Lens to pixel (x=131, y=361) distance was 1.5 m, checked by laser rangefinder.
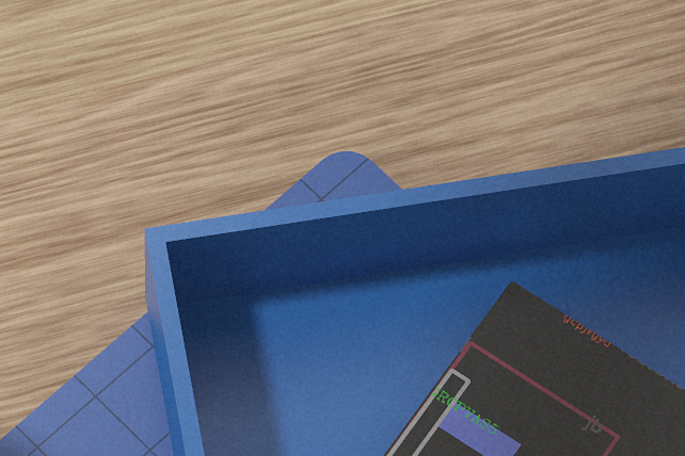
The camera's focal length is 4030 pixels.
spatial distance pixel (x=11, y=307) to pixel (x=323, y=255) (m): 0.12
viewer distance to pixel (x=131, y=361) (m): 1.5
